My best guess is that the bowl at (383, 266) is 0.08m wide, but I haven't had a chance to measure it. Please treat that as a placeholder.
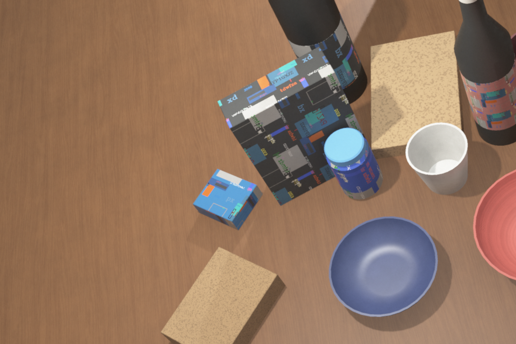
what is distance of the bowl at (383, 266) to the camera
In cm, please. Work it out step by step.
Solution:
Physical span ≈ 15.1 cm
Edge pixels: (329, 266), (436, 266)
Apparent span = 436 - 329 = 107 px
Focal length ≈ 960 px
Distance from the camera = focal length × physical span / apparent span = 960 × 15.1 / 107 = 135.5 cm
